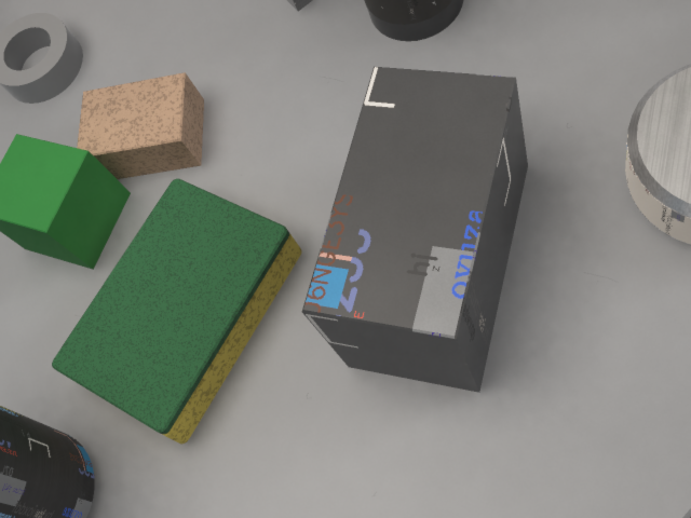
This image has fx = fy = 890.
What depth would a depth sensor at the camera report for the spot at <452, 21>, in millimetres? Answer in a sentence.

The spot at <452, 21> sits 492 millimeters from the camera.

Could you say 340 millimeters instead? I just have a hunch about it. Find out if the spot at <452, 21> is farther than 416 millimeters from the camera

yes

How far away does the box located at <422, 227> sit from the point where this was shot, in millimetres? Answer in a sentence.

Along the camera's viewing axis, the box located at <422, 227> is 358 millimeters out.

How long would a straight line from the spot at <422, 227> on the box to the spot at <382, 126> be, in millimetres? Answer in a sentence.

A string stretched from the spot at <422, 227> on the box to the spot at <382, 126> would measure 53 millimeters.

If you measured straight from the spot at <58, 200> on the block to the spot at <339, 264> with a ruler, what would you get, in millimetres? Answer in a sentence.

The Euclidean distance from the spot at <58, 200> on the block to the spot at <339, 264> measures 171 millimeters.

